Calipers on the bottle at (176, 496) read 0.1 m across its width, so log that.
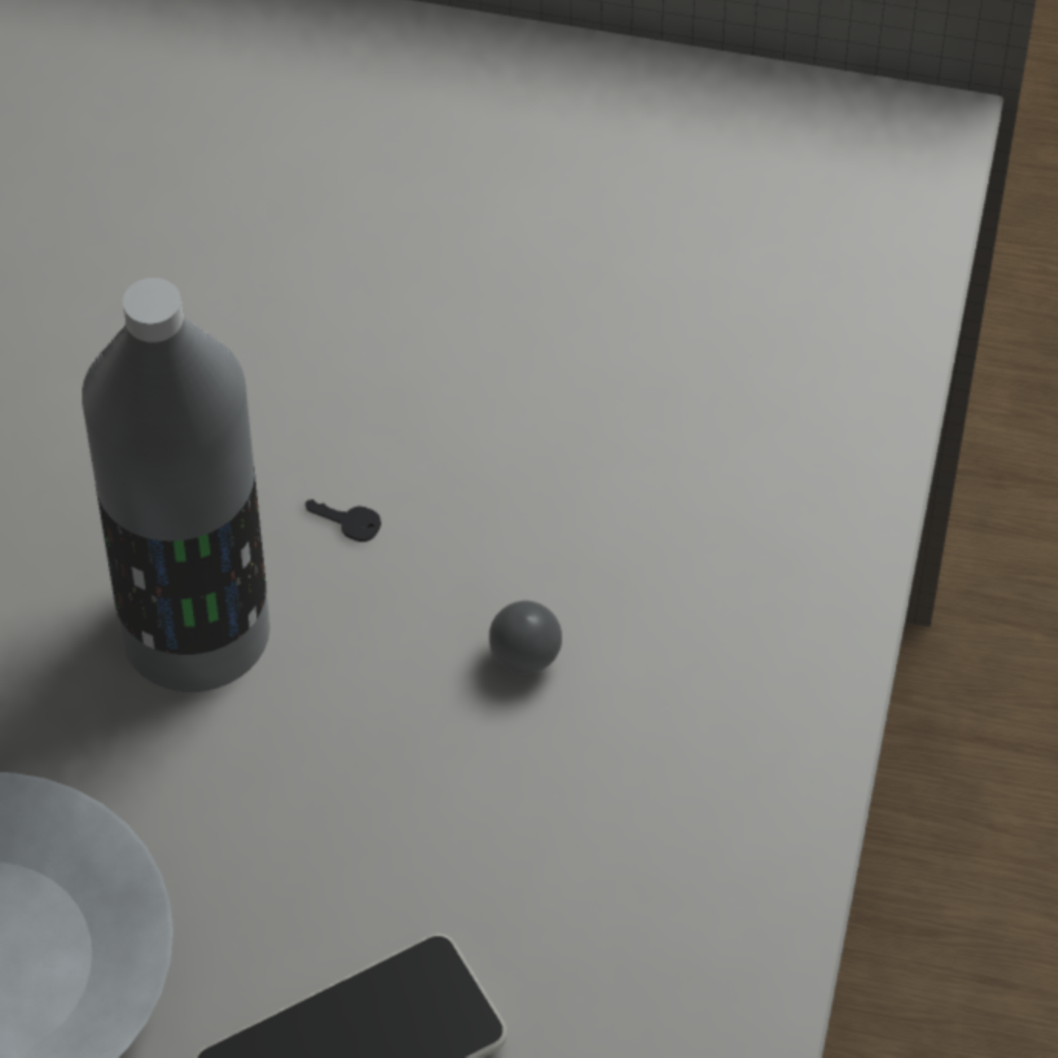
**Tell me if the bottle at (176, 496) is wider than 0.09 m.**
Yep

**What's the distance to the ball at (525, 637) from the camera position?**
Around 2.43 m

